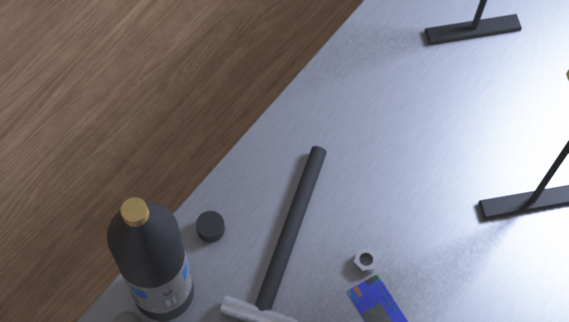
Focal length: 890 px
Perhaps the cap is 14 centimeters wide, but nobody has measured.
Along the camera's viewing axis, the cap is 130.9 centimeters out.
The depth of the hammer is 129.2 centimeters.
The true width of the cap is 4.1 centimeters.
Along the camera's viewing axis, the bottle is 105.5 centimeters out.
